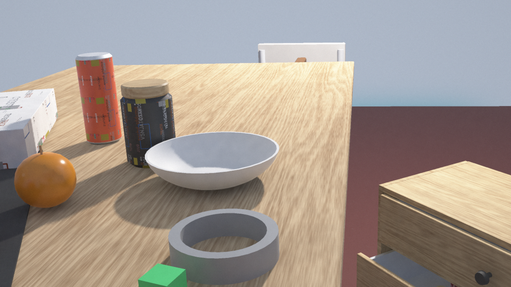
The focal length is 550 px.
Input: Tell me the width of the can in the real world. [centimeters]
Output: 5.2 cm.
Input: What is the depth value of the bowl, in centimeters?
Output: 72.1 cm.
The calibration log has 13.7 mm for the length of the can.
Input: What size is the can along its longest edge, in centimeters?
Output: About 13.7 cm, going by the photo. Is 13.7 mm a typo?
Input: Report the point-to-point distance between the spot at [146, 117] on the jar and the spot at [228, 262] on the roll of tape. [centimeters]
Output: 31.2 cm.
